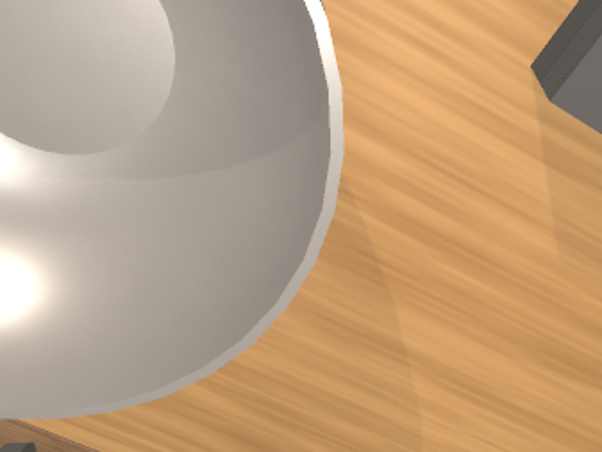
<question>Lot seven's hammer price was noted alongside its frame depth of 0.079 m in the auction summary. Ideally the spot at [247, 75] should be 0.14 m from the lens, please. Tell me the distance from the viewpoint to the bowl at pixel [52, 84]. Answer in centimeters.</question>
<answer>23.2cm</answer>
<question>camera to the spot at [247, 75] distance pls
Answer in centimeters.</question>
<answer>21.4cm</answer>
